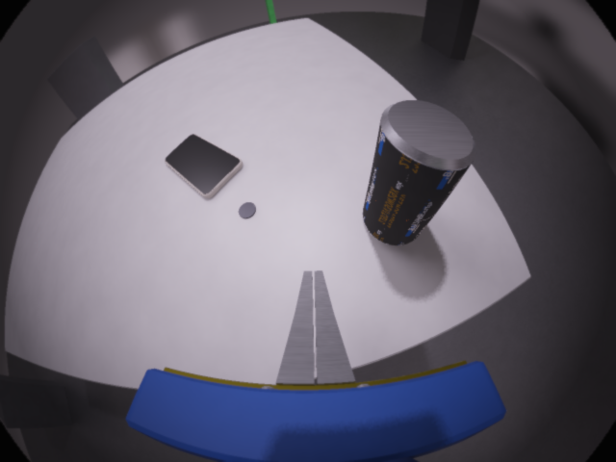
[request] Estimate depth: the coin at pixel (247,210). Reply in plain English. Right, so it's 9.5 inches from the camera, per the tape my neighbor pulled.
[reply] The camera sees the coin at pixel (247,210) at a depth of 9.5 inches.
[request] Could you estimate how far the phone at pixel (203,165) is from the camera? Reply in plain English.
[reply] In camera coordinates, the phone at pixel (203,165) has a depth of 10.8 inches.
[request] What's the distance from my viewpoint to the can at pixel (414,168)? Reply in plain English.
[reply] The camera is separated from the can at pixel (414,168) by 4.4 inches.
